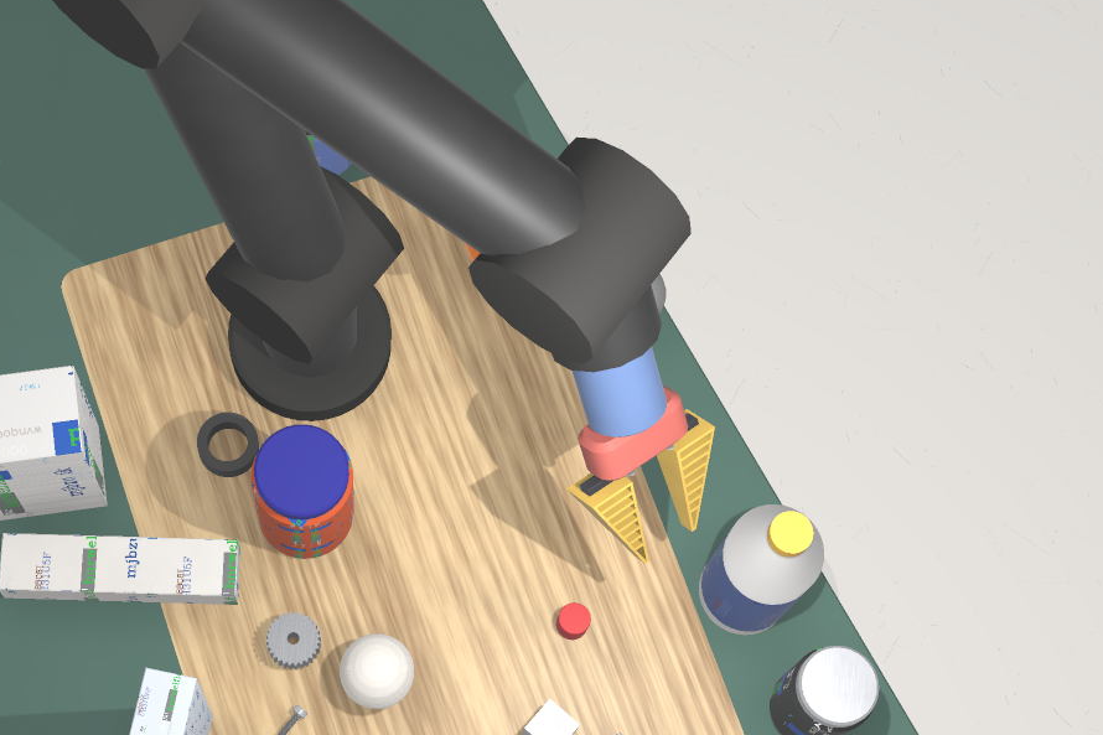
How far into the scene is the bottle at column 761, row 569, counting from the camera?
1.56 m
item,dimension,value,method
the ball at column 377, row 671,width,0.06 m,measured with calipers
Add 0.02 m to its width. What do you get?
0.08 m
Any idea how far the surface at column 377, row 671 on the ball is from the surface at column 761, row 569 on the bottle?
0.32 m
